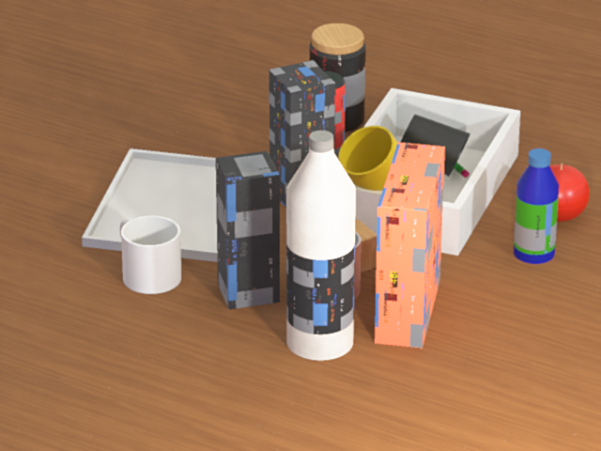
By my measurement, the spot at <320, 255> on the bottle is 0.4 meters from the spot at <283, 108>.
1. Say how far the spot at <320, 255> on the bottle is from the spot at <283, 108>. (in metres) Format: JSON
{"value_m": 0.4}
